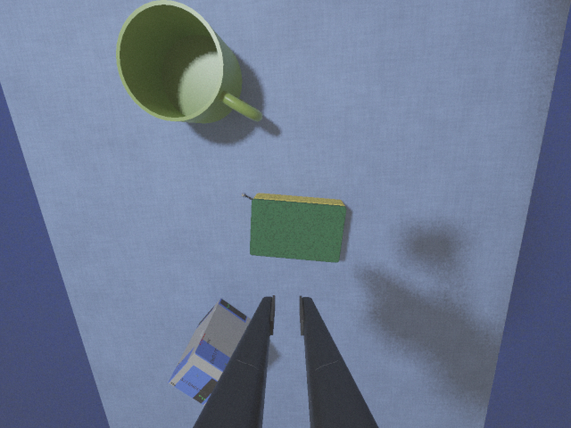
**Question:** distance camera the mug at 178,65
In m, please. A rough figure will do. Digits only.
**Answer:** 0.29

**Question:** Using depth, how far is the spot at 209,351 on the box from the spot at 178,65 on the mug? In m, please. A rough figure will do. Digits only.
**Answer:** 0.3

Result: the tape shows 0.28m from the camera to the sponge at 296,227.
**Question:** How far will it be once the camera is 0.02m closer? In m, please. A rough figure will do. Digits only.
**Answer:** 0.26

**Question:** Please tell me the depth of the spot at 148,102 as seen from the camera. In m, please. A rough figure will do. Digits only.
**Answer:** 0.23

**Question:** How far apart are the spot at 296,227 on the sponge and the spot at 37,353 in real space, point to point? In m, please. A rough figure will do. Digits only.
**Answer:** 1.72

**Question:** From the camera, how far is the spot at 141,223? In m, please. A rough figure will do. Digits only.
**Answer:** 0.32

